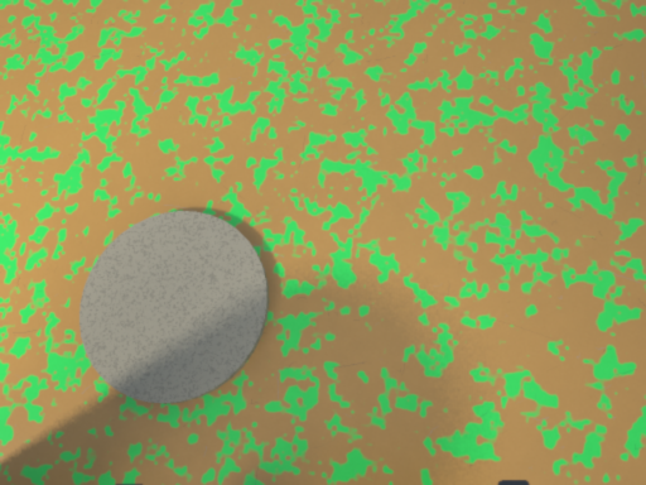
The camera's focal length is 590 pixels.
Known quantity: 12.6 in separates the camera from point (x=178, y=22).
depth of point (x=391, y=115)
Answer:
11.2 in from the camera.
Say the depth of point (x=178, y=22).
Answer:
No need to estimate: it's 12.6 in.
